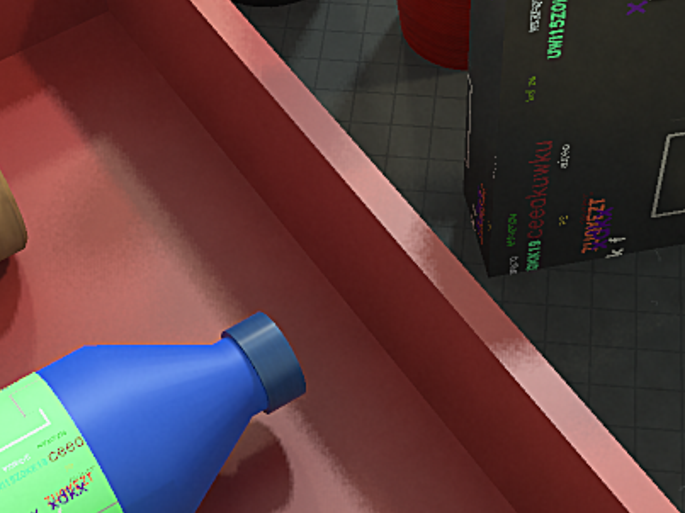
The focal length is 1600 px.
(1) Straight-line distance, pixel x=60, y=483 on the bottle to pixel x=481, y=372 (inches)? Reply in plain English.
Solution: The vector from pixel x=60, y=483 on the bottle to pixel x=481, y=372 has a length of 5 inches.
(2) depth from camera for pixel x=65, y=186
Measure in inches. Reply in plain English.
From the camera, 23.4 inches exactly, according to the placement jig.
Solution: Along the camera's viewing axis, pixel x=65, y=186 is 23.4 inches out.
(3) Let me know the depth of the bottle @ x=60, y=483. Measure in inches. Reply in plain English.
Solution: The z-distance from the camera to the bottle @ x=60, y=483 is 17.9 inches.
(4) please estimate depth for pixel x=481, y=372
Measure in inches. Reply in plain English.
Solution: Pixel x=481, y=372 has a depth from the camera of 18.7 inches.
